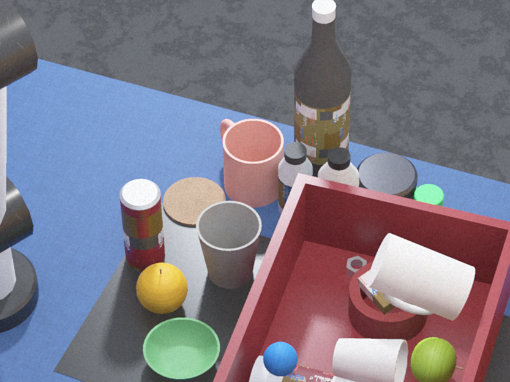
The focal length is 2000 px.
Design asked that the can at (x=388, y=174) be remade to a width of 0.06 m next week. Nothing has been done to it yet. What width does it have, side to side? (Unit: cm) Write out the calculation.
Distance ≈ 273.9 cm
Endpoints: (358, 166), (417, 179)
Span in the image = √((417 - 358)² + (179 - 166)²) = 60 px
Actual span = distance · span in the image / focal length = 273.9 · 60 / 2000 = 8.2 cm
